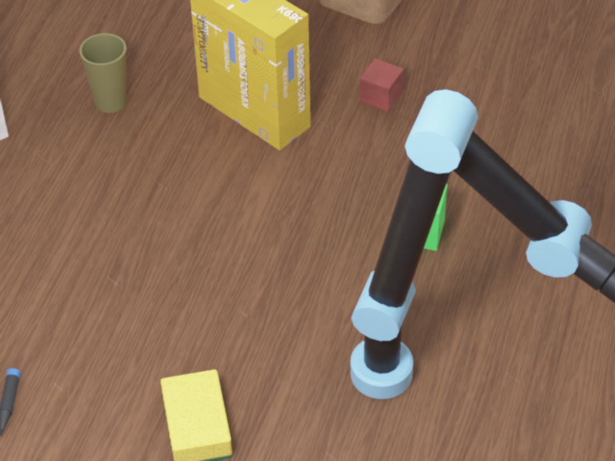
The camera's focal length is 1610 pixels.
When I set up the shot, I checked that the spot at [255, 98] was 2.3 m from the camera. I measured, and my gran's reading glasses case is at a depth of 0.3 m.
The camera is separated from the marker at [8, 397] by 2.04 m.
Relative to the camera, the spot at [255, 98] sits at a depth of 2.3 m.
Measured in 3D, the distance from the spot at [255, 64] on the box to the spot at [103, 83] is 0.24 m.
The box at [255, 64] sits 2.25 m from the camera.
